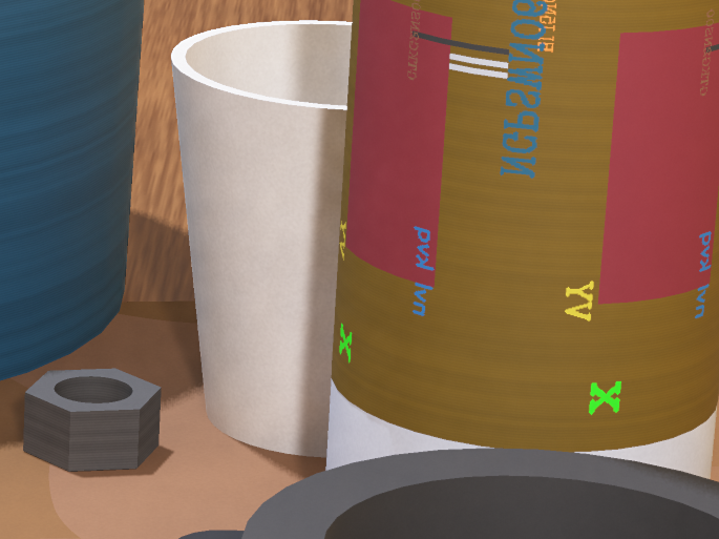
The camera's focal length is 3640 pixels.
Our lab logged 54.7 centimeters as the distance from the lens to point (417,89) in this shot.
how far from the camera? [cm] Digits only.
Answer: 54.7
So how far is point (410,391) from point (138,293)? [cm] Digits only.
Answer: 17.3
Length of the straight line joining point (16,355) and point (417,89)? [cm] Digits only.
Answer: 14.8
